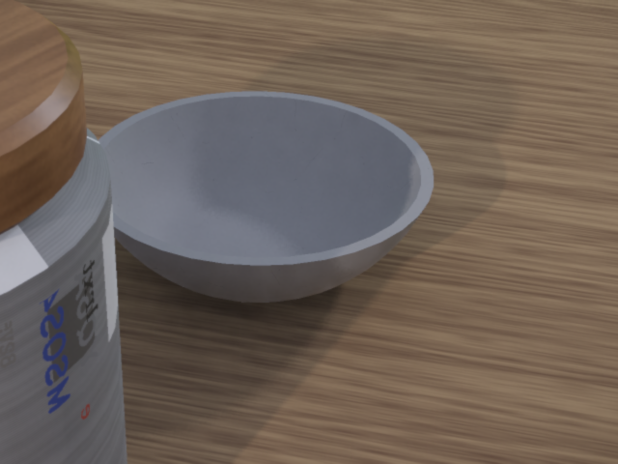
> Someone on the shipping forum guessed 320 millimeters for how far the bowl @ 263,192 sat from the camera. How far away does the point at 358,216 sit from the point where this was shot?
323 millimeters
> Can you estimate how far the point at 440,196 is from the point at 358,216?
33 millimeters
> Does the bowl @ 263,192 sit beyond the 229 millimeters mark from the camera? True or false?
true
